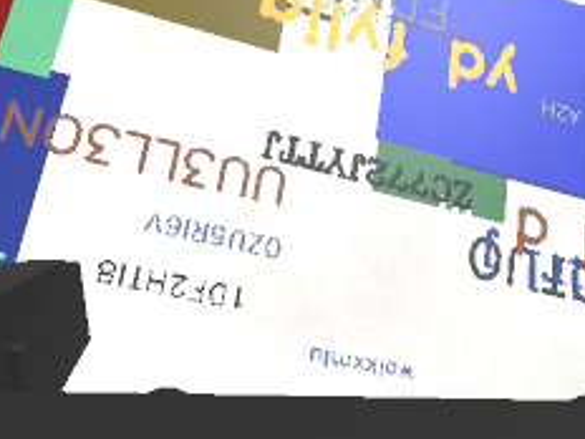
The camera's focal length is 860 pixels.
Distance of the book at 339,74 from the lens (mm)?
178 millimetres
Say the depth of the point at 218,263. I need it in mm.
160 millimetres
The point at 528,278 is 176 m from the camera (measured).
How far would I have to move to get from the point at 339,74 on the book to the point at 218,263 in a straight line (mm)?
48 millimetres
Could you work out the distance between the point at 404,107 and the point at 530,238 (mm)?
39 millimetres
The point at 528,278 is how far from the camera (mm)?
It looks closer to 176 millimetres, so I'd double-check that 176 m.
